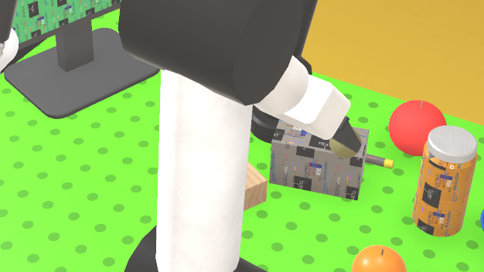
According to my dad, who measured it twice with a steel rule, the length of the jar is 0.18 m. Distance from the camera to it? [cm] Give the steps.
True size ~ 18.0 cm (from the question)
Edge pixels: (435, 236), (455, 126)
Apparent size = sqrt((455 - 435)**2 + (236 - 126)**2) = 112 px
Focal length ~ 920 px
Depth = focal length * true size / apparent size = 920 * 18.0 / 112 = 147.9 cm
